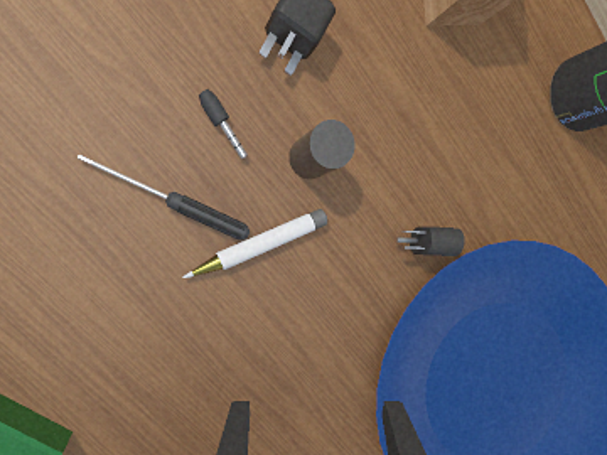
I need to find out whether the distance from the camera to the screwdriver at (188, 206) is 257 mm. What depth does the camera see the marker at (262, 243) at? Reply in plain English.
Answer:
About 365 mm from the camera.
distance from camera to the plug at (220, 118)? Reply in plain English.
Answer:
362 mm from the camera.
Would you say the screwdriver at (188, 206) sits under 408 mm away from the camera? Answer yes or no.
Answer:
yes
